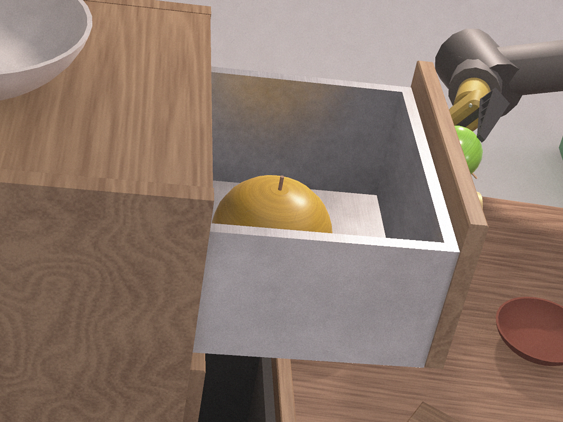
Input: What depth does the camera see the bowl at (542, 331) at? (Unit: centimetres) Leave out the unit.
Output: 140.4
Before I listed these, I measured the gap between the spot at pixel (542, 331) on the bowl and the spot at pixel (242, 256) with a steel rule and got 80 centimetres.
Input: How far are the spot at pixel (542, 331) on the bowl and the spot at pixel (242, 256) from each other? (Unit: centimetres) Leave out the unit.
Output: 80
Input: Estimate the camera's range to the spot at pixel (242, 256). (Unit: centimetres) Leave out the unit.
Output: 62.8
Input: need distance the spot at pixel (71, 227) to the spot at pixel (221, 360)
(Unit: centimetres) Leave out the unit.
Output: 35.9
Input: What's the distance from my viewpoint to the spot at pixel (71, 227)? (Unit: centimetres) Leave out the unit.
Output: 58.5
